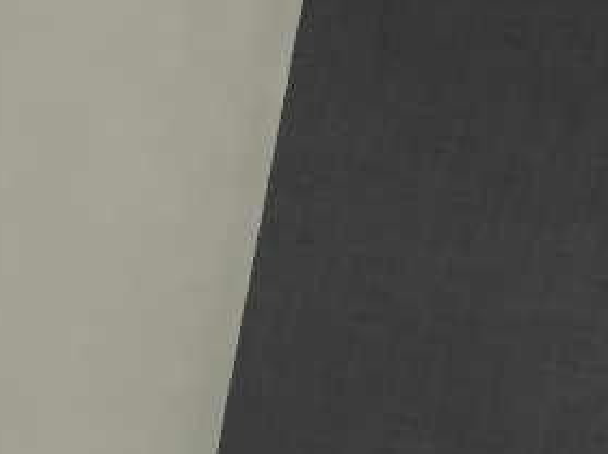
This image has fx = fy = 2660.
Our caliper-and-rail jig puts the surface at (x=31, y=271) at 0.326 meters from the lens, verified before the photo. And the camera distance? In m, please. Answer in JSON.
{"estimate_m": 0.326}
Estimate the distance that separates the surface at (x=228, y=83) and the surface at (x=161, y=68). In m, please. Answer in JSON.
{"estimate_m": 0.017}
